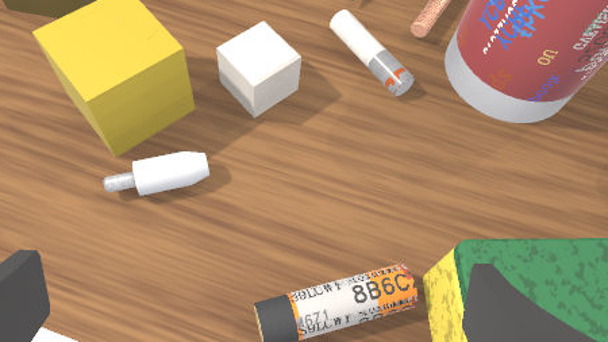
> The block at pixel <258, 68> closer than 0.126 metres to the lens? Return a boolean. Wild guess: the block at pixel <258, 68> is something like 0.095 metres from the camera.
false
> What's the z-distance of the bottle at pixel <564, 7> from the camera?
The camera is 0.152 metres from the bottle at pixel <564, 7>.
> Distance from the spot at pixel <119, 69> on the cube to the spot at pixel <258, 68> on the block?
It's about 0.048 metres.
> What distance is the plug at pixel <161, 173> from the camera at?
It's 0.167 metres away.
